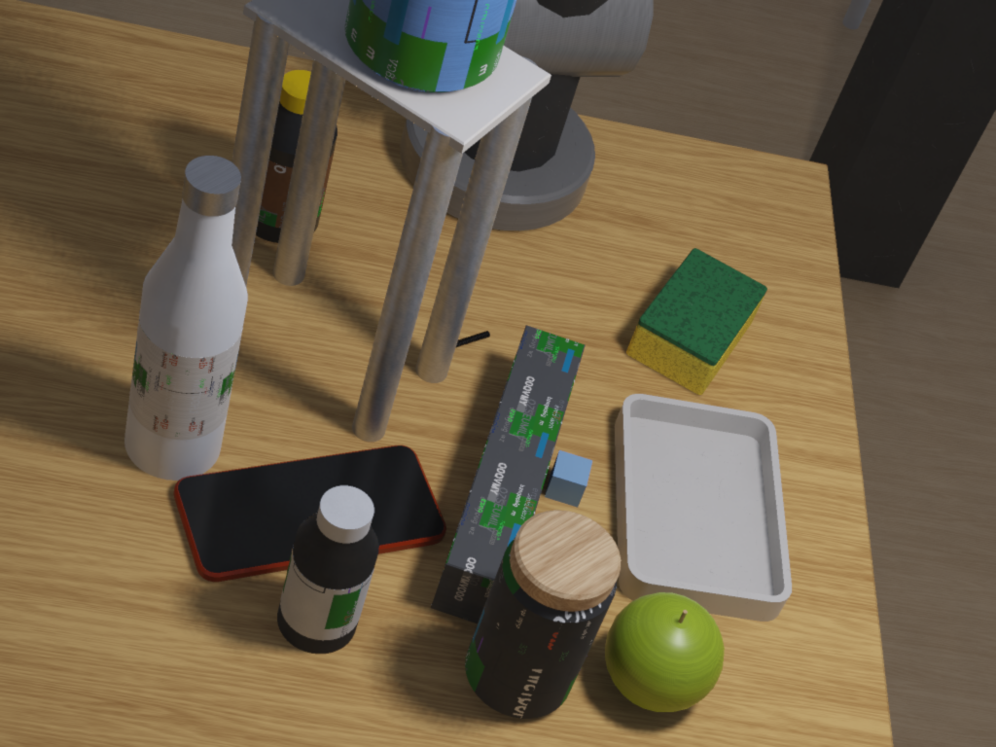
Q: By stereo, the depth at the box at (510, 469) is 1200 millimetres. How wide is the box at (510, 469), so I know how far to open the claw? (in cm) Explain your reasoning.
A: Depth ≈ 120.0 cm (from the question)
Edge pixels: (479, 466), (542, 488)
Size in the image = √((542 - 479)² + (488 - 466)²) = 67 px
Focal length ≈ 1890 px
Actual size = depth · size in the image / focal length = 120.0 · 67 / 1890 = 4.3 cm
